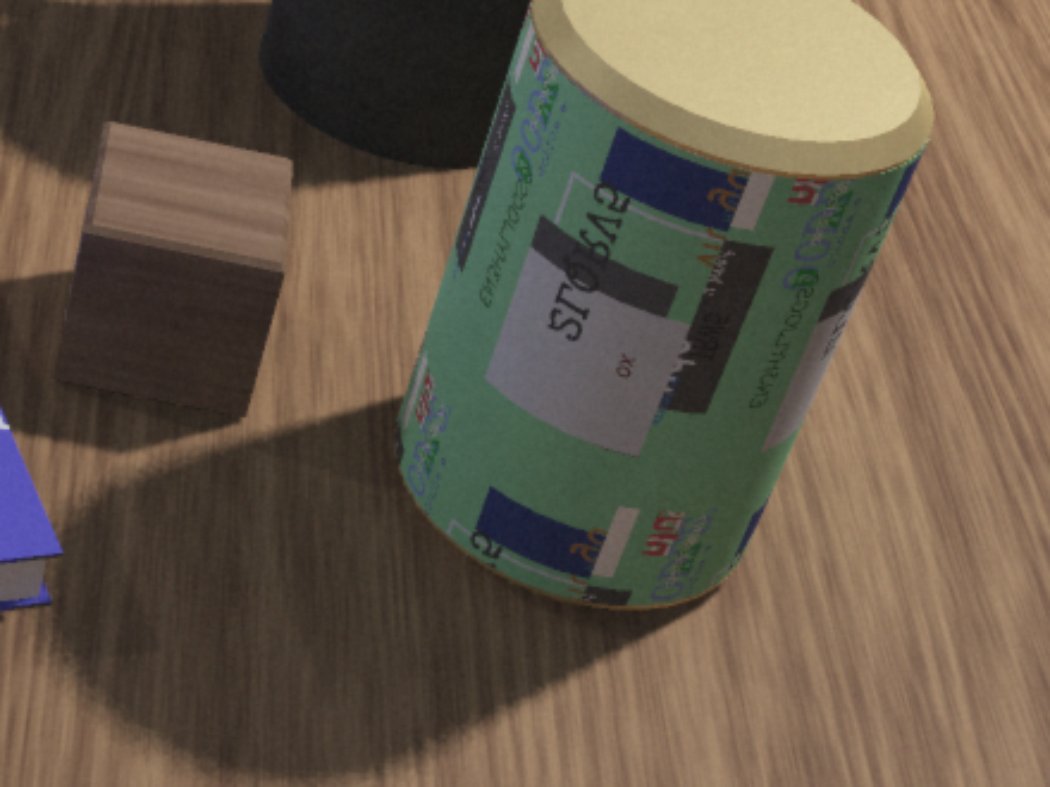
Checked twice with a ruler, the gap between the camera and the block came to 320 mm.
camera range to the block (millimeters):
320
